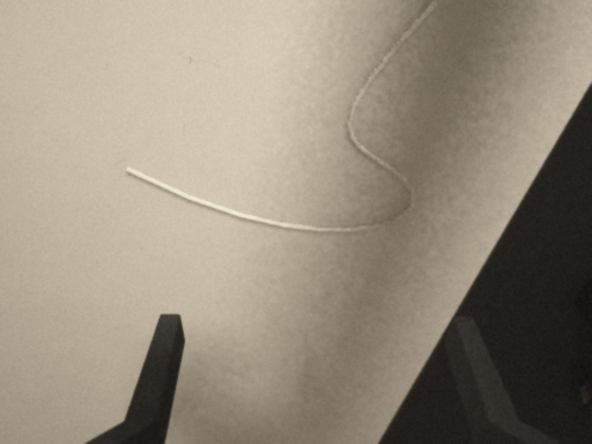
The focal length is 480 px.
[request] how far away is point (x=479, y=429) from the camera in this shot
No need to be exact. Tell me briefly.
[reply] The range from the camera to point (x=479, y=429) is 11 centimeters.
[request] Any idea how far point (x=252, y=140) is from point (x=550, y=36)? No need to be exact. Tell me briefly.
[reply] A string stretched from point (x=252, y=140) to point (x=550, y=36) would measure 18 centimeters.
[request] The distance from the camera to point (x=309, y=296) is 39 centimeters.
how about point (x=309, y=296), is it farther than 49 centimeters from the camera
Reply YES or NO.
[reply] NO
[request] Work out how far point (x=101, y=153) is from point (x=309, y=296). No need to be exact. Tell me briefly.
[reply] In the real scene, point (x=101, y=153) and point (x=309, y=296) are separated by 19 centimeters, point to point.
